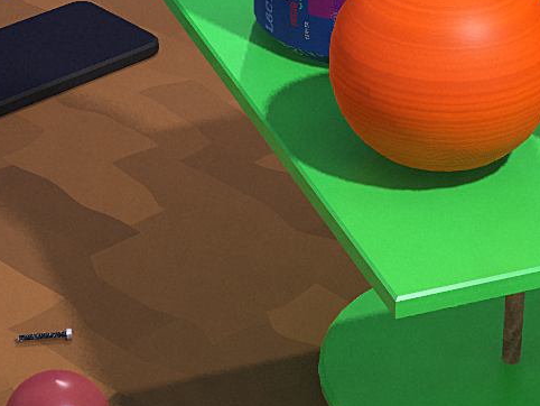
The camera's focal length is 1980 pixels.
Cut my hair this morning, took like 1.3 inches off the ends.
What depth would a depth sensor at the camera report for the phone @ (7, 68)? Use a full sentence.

The z-distance from the camera to the phone @ (7, 68) is 39.2 inches.

